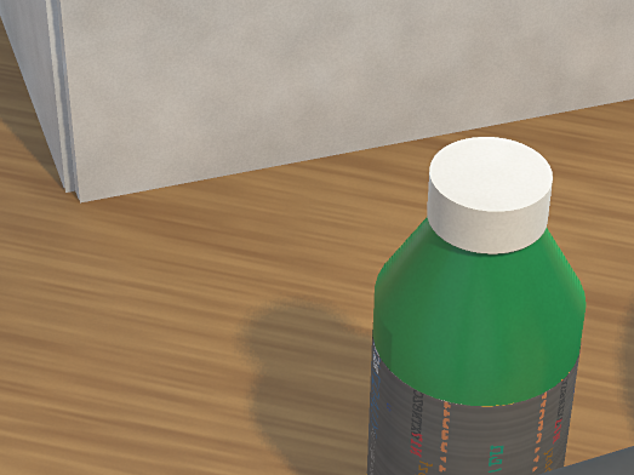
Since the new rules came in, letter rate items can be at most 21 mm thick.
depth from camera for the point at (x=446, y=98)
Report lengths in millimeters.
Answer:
Approximately 660 mm.
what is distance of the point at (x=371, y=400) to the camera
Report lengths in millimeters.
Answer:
481 mm from the camera.
